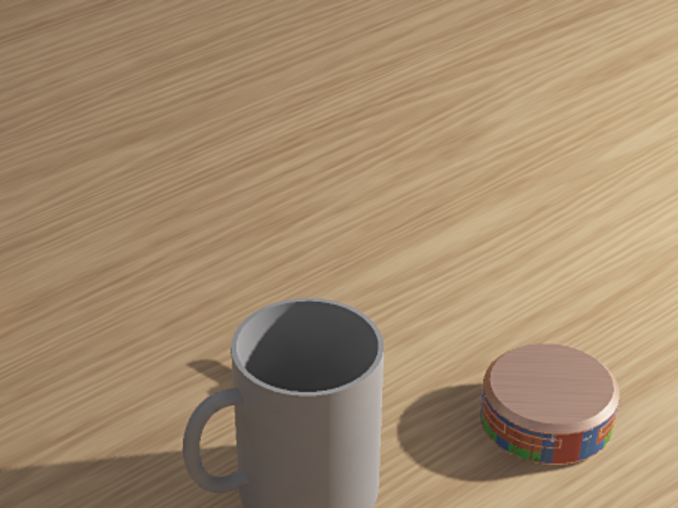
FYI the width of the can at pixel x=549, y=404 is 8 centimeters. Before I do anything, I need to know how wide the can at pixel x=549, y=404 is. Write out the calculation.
Real size = 8.0 cm (your figure)
There's nothing to calculate: the width is 8.0 cm.
